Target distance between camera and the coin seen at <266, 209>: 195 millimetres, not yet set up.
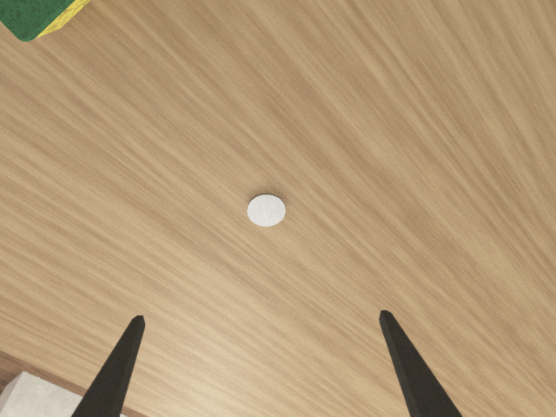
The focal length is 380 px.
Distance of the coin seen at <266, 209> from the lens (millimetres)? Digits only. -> 229
